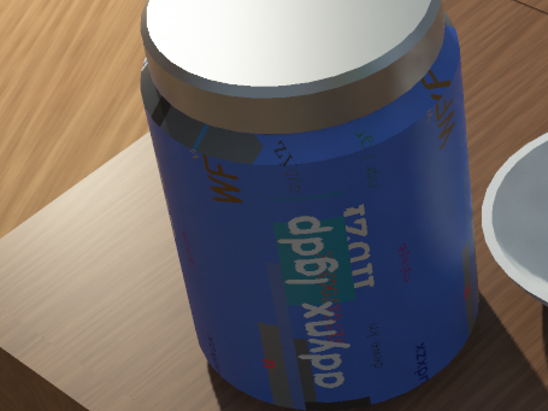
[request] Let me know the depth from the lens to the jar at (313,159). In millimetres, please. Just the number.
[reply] 427
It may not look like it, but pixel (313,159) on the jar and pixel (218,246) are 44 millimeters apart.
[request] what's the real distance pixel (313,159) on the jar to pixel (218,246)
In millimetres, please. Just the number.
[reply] 44
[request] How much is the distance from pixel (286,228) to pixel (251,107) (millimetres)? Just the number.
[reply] 36
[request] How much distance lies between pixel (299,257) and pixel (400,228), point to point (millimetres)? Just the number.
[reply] 27
